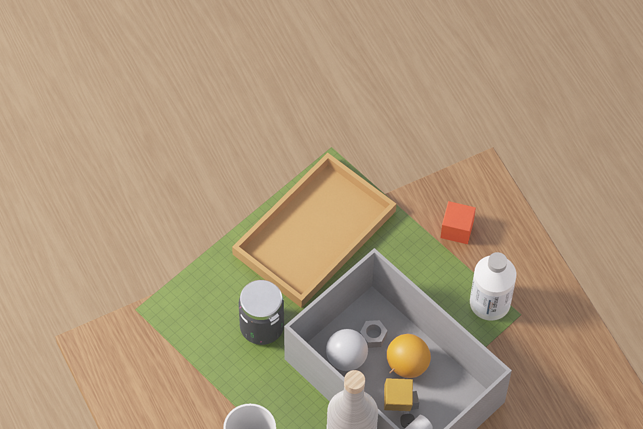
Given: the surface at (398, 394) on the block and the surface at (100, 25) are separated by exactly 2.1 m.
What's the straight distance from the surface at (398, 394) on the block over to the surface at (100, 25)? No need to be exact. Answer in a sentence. I'll go with the given 2.1 m.
